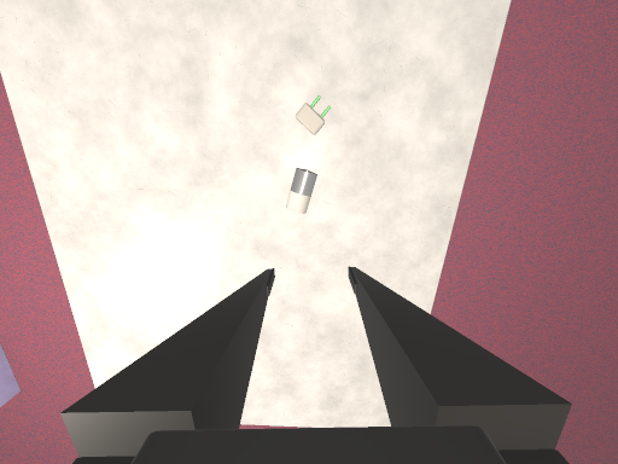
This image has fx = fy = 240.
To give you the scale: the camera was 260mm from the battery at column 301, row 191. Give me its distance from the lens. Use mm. 260
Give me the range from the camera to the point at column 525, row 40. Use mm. 677
